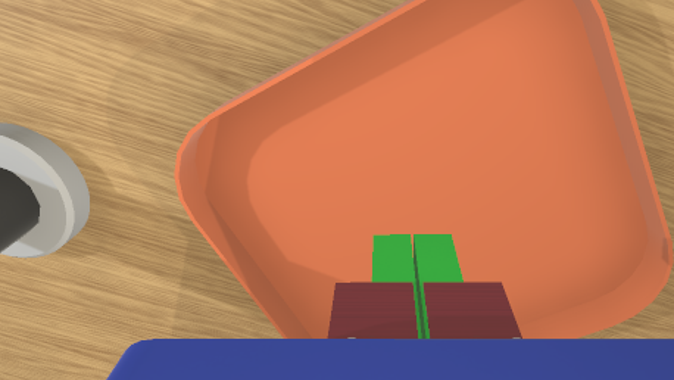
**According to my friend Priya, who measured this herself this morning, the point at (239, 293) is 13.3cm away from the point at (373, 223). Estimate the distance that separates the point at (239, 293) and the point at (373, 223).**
13.3cm.

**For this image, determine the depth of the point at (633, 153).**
27.4cm.

